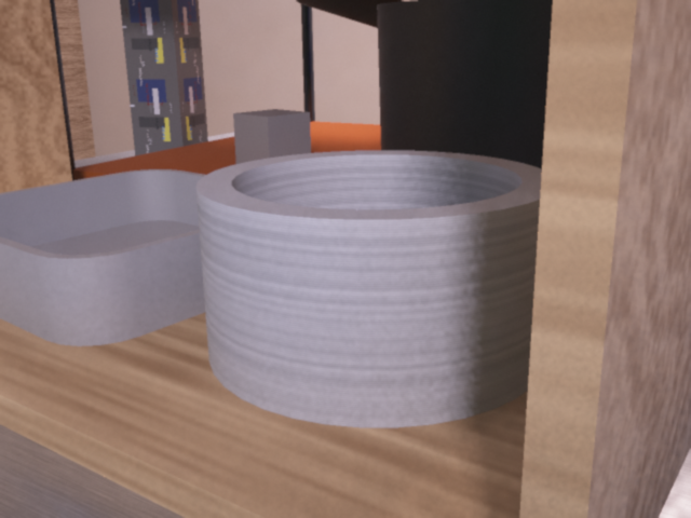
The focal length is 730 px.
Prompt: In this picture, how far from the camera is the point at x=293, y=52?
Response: 3845mm from the camera.

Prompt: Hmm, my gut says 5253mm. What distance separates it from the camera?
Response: I'd estimate 3845mm.

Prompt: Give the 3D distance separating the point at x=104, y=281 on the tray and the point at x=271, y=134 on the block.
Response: About 247mm.

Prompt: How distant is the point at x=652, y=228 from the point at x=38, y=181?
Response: Just about 383mm.

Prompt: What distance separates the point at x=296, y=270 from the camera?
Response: Estimated at 157mm.

